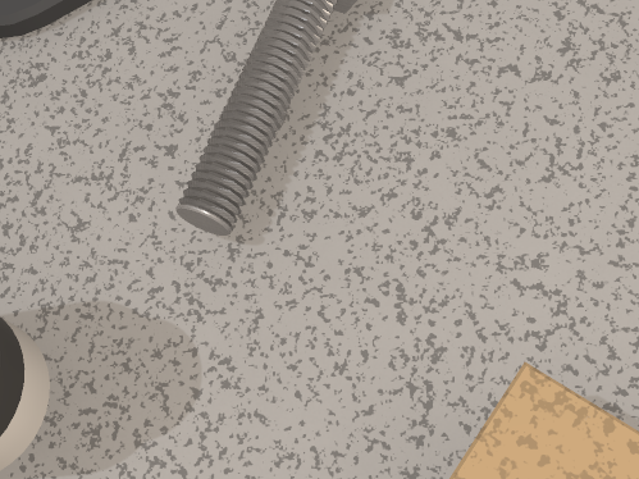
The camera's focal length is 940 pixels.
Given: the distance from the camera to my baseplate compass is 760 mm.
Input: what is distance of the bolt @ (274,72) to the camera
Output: about 246 mm
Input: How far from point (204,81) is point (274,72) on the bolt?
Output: about 32 mm
